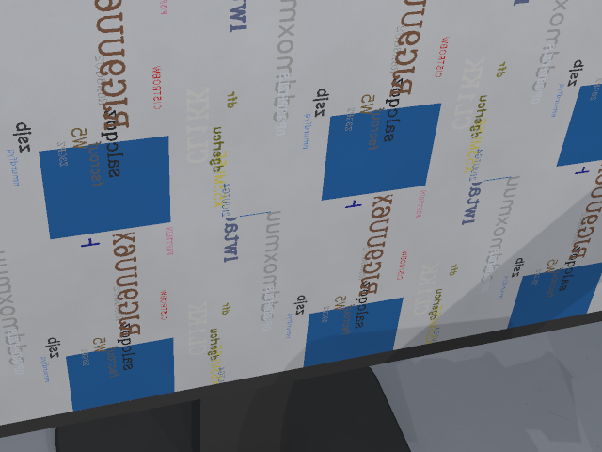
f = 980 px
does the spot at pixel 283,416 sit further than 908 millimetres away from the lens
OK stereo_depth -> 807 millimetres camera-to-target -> no
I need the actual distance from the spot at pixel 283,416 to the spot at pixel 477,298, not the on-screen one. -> around 188 millimetres
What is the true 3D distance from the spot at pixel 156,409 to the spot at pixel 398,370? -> around 238 millimetres
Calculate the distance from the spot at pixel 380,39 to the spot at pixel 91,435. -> around 470 millimetres
